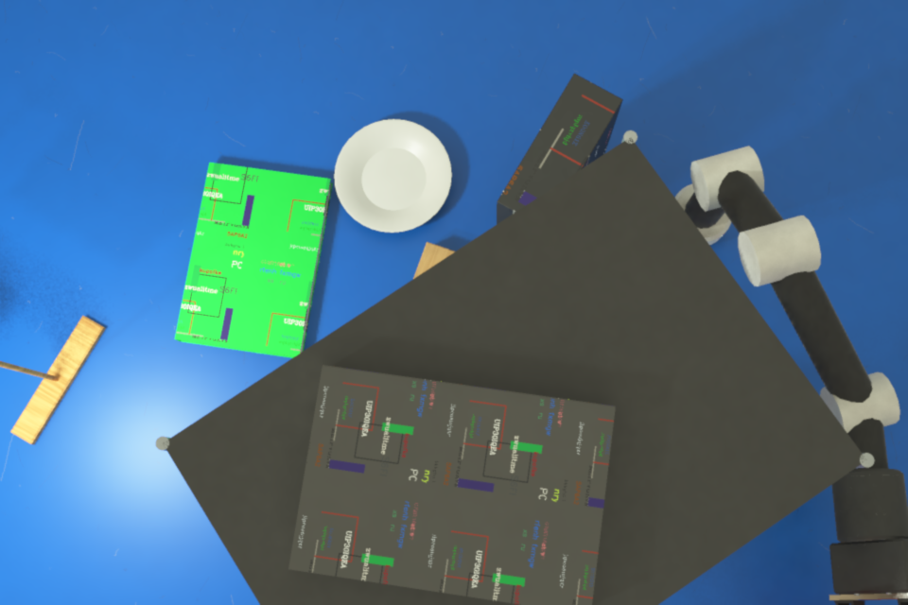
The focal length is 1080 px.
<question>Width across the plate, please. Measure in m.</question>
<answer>Approximately 0.14 m</answer>
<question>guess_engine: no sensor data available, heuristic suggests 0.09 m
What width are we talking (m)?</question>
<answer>Approximately 0.14 m</answer>
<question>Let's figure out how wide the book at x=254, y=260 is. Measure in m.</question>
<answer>Approximately 0.15 m</answer>
